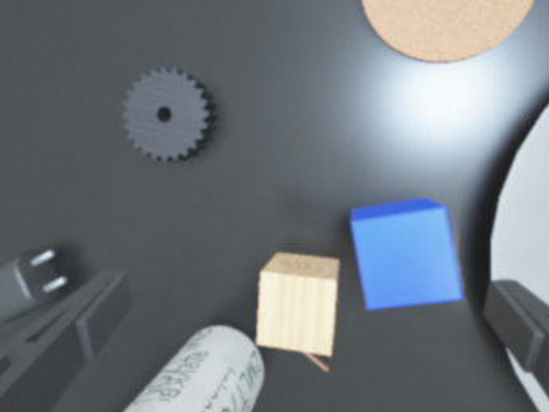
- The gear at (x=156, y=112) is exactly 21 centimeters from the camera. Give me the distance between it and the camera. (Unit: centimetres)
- It's 21cm, as stated.
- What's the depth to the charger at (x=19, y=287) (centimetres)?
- 23.4cm from the camera.
